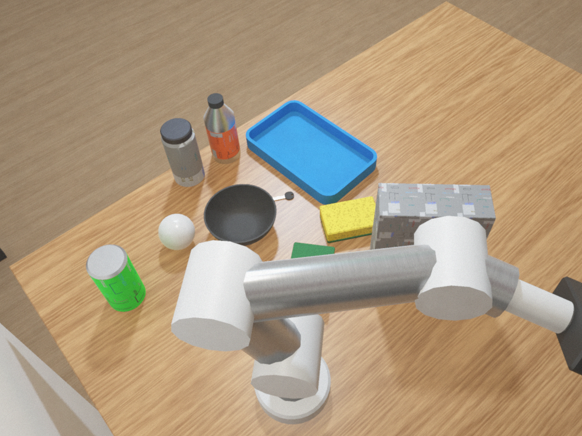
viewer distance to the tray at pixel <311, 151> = 114.9cm
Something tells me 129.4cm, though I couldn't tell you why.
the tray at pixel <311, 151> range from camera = 114.9cm
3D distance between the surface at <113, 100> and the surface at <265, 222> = 191.6cm
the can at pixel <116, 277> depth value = 86.4cm
